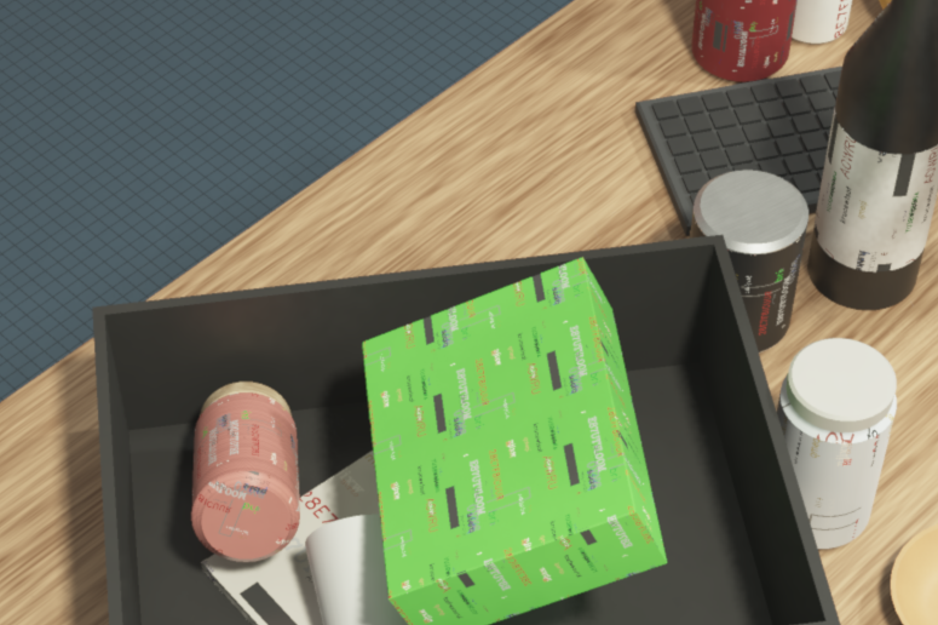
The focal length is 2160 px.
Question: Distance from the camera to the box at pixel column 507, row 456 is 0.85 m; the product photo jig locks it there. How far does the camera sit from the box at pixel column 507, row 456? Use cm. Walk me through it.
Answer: Distance from the camera = 85.0 cm (your figure)
So the depth is 85.0 cm.
